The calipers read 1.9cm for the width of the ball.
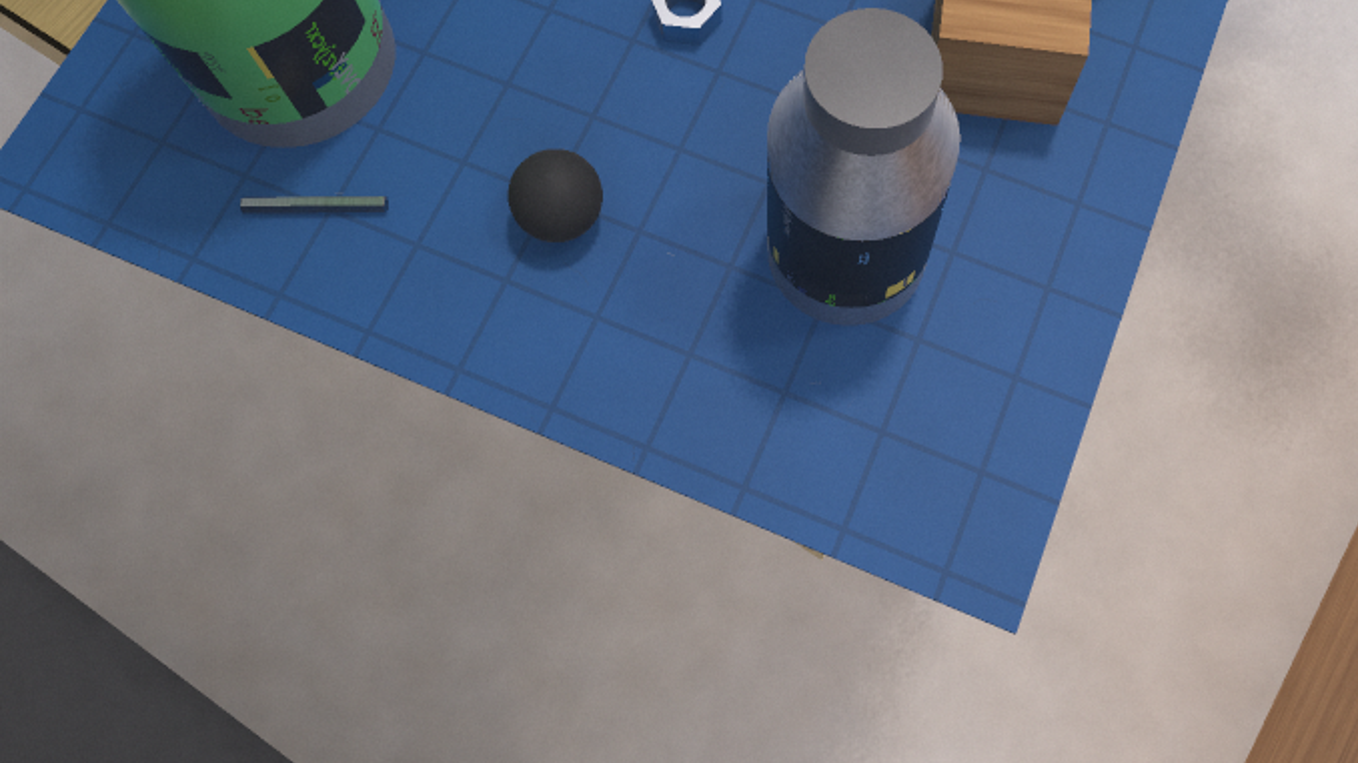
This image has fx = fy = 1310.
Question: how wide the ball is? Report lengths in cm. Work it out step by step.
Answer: Real size ~ 1.9 cm (from the question)
So the width is 1.9 cm.
